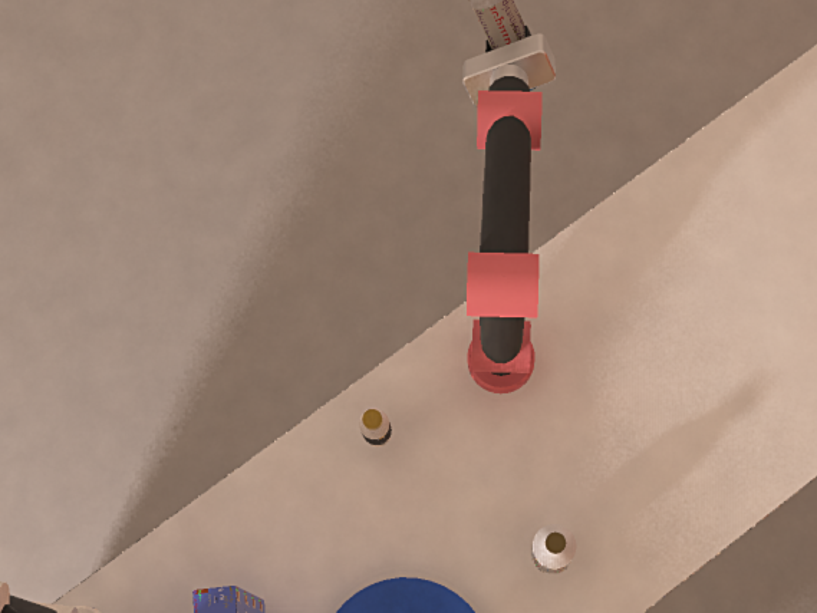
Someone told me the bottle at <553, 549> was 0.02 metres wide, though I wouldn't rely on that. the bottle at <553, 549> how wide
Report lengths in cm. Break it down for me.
Distance ~ 229.8 cm
Edge pixels: (531, 549), (575, 549)
Size in the image = 575 - 531 = 44 px
Focal length ~ 1580 px
Actual size = distance * size in the image / focal length = 229.8 * 44 / 1580 = 6.4 cm
